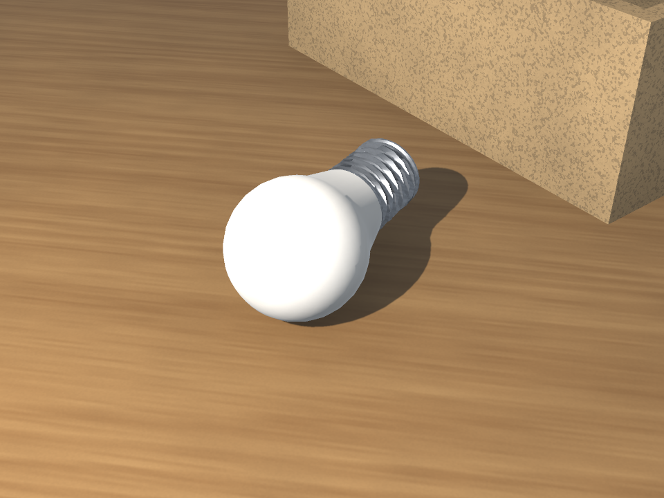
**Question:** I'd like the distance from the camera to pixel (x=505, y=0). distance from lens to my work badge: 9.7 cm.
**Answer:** Approx. 32.2 cm.

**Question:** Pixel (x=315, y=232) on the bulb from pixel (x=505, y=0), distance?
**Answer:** Approx. 12.9 cm.

